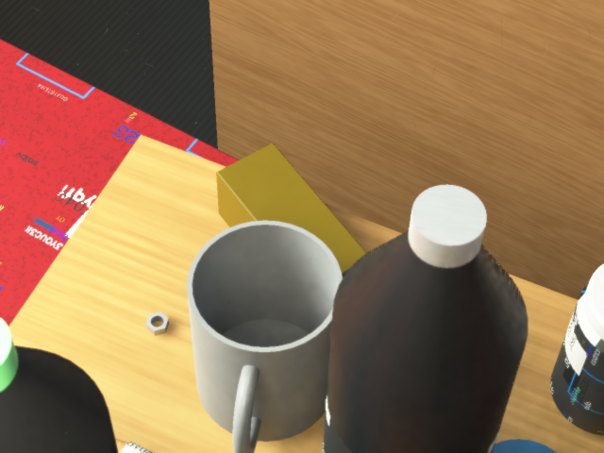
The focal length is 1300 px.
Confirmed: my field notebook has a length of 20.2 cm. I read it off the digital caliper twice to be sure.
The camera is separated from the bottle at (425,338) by 54.5 cm.
